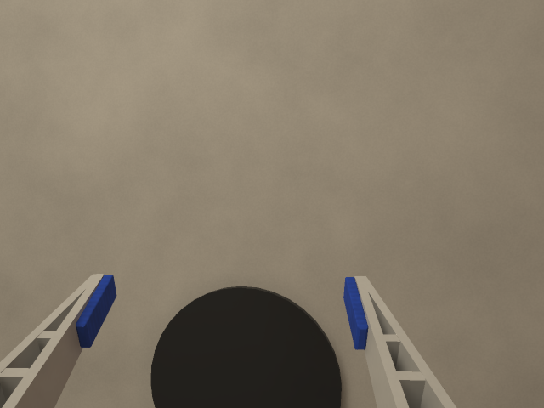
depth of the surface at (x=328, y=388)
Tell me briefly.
The scene depth at the surface at (x=328, y=388) is 20.7 centimeters.

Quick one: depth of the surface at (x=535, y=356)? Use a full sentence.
Along the camera's viewing axis, the surface at (x=535, y=356) is 19.6 centimeters out.

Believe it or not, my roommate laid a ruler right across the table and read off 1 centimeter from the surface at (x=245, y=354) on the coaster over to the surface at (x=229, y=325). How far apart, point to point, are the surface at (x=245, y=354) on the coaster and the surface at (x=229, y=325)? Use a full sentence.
Taking depth into account, the surface at (x=245, y=354) on the coaster and the surface at (x=229, y=325) are 1 centimeter apart.

